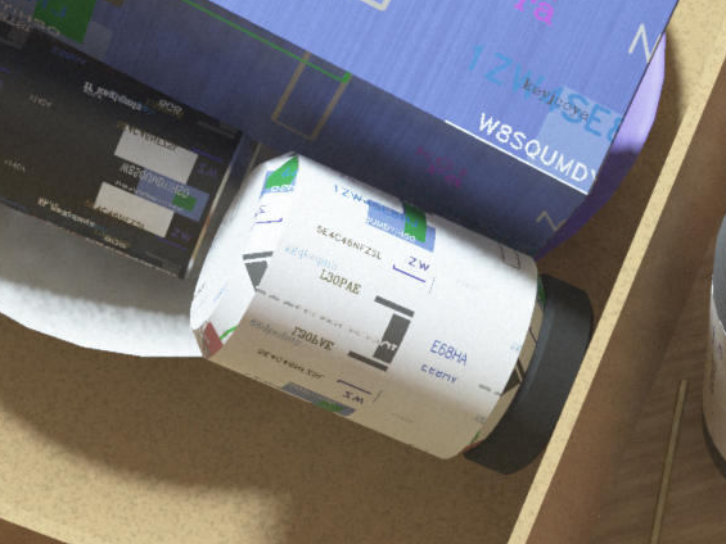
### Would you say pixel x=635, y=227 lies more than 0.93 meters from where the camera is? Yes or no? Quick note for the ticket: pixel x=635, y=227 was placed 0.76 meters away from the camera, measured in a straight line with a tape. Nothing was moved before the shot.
no

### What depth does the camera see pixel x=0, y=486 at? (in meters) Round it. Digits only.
0.74

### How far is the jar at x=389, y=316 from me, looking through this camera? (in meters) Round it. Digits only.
0.66

